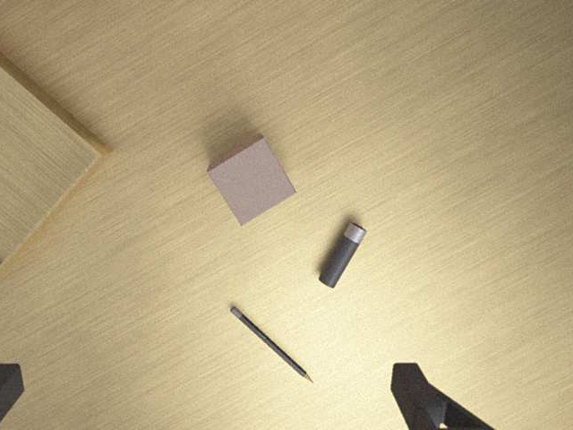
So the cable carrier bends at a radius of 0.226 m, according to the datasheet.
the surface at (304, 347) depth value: 0.451 m
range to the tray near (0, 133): 0.363 m
